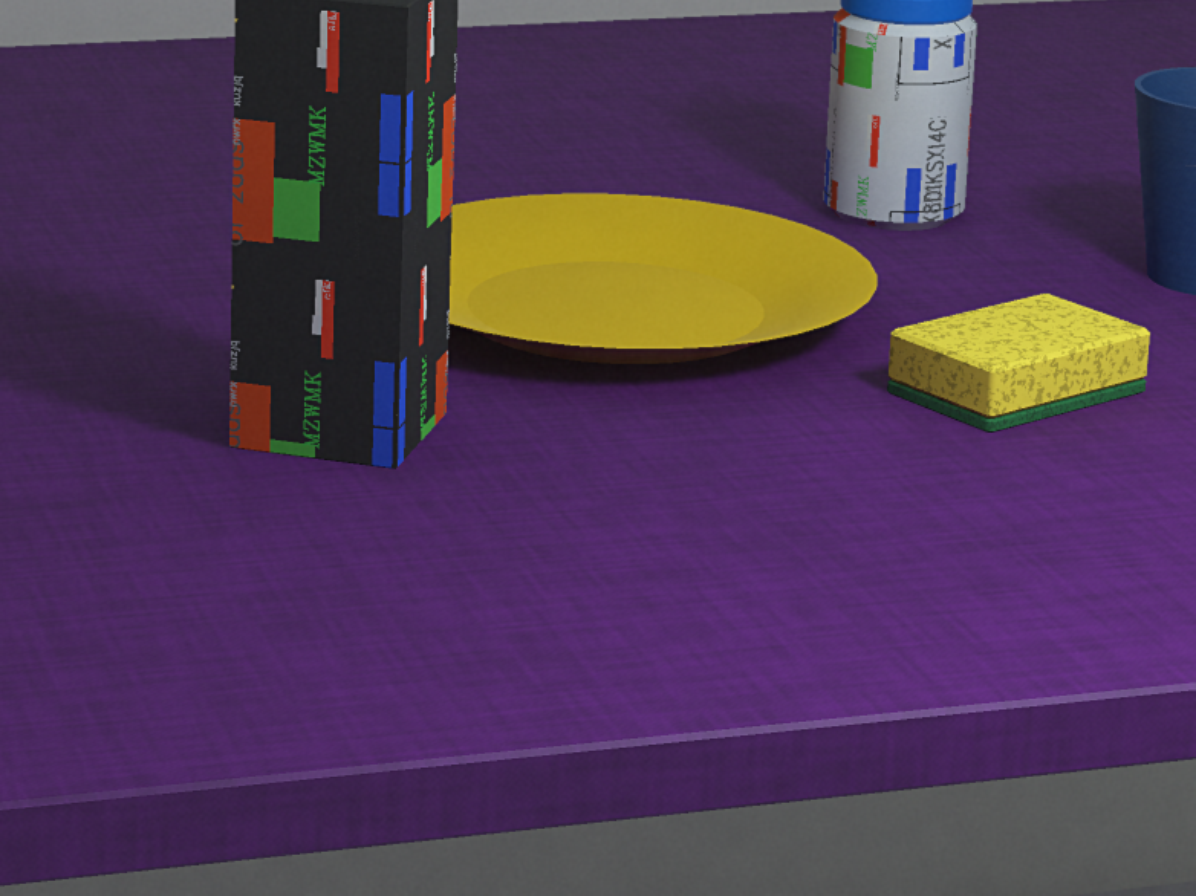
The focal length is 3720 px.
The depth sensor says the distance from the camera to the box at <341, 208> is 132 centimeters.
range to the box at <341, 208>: 132 centimeters
